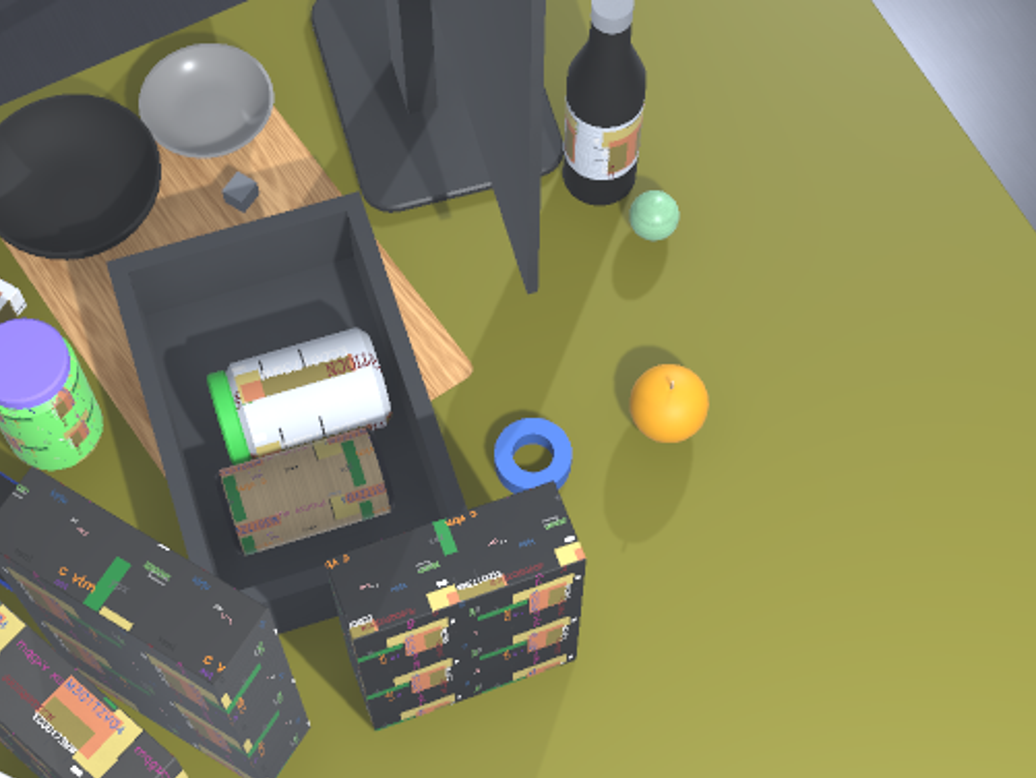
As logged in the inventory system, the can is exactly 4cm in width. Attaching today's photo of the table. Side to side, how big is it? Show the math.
Actual size ≈ 4.0 cm (your figure)
Answer: 4.0 cm
